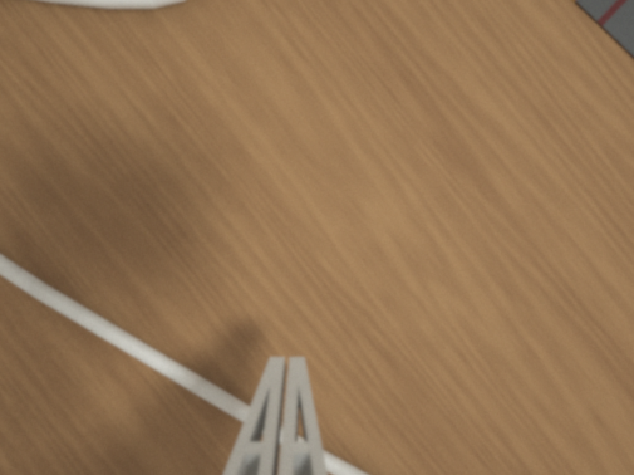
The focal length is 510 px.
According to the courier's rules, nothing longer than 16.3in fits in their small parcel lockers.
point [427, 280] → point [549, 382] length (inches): 1.9
